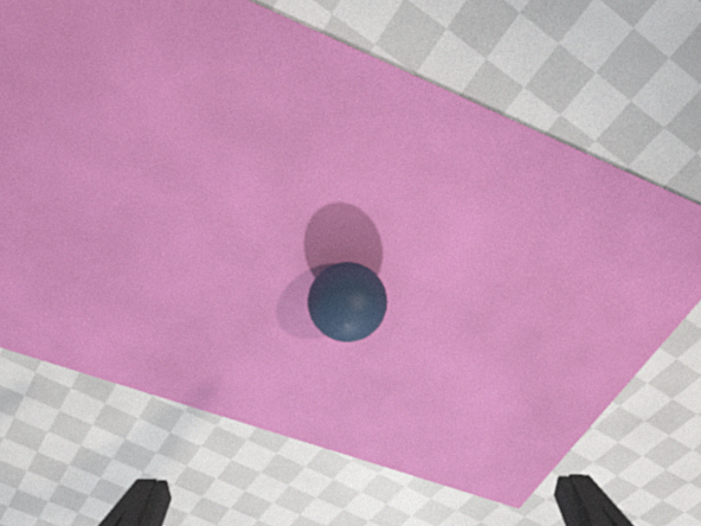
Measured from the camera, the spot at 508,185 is 23.5 centimetres away.
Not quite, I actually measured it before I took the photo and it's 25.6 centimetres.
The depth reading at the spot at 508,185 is 25.6 centimetres.
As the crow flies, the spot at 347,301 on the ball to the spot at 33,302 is 17.9 centimetres.
